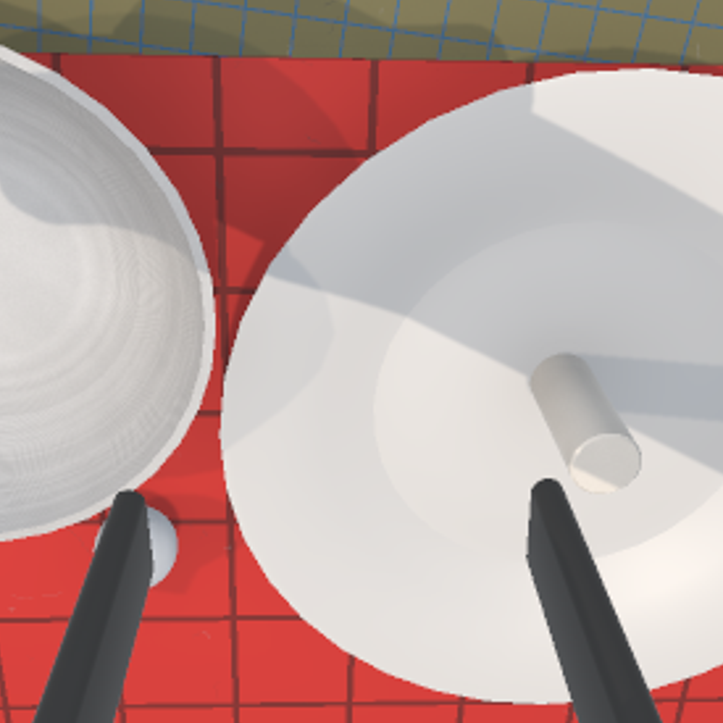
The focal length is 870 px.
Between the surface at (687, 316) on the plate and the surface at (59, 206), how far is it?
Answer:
19.9 centimeters
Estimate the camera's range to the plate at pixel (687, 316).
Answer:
28.2 centimeters
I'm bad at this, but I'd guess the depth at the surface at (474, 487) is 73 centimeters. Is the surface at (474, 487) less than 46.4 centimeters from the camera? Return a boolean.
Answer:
true
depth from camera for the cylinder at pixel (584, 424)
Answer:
25.1 centimeters
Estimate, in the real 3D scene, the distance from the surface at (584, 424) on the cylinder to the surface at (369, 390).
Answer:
7.1 centimeters
